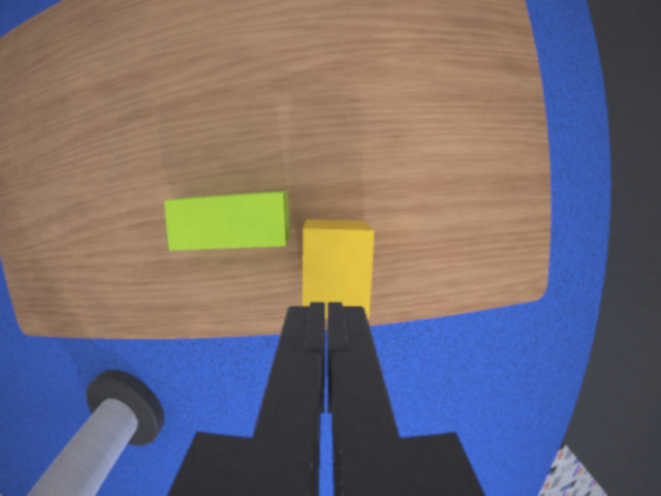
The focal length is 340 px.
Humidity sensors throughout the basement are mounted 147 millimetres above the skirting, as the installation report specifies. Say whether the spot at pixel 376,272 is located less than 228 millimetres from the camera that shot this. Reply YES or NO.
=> NO.
